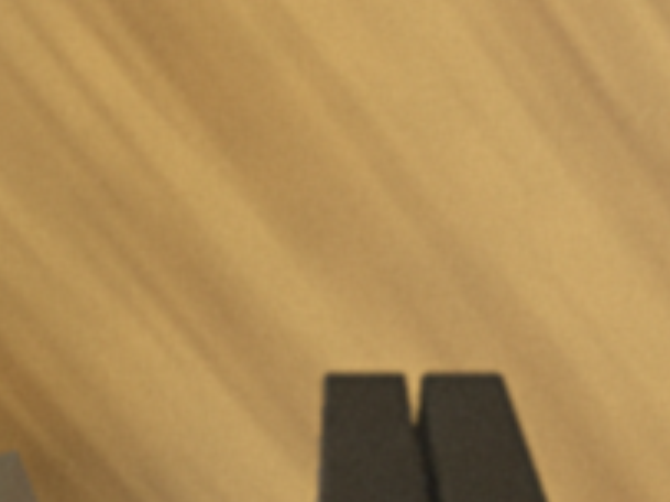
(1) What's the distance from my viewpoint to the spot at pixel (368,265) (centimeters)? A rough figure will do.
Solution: Around 19 centimeters.
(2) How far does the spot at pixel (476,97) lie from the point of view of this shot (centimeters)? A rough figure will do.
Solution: Around 18 centimeters.
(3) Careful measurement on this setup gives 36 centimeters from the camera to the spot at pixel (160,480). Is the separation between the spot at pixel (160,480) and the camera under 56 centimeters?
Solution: Yes.
